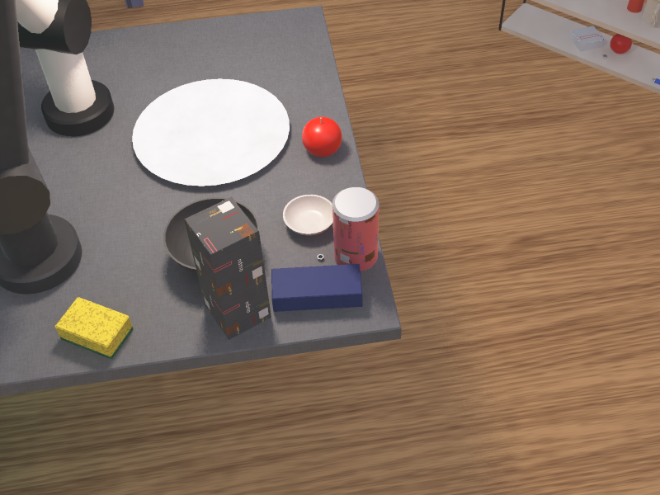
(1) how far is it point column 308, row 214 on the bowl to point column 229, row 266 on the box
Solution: approximately 28 cm
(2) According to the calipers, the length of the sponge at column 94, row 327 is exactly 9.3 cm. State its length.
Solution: 9.3 cm
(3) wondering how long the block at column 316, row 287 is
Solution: approximately 12.7 cm
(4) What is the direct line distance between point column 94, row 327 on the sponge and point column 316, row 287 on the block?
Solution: approximately 31.4 cm
